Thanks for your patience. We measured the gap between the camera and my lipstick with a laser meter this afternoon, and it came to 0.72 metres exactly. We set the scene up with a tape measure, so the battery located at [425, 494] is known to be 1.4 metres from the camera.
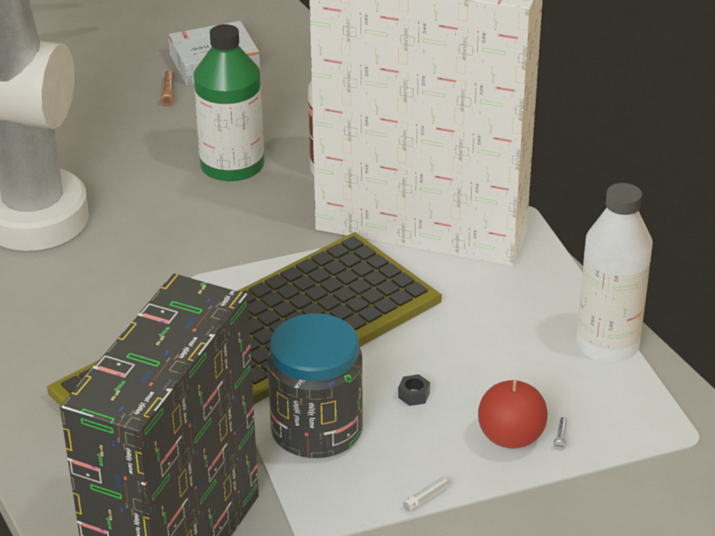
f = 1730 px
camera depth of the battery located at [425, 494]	1.4 metres.
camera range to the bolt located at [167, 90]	1.88 metres.
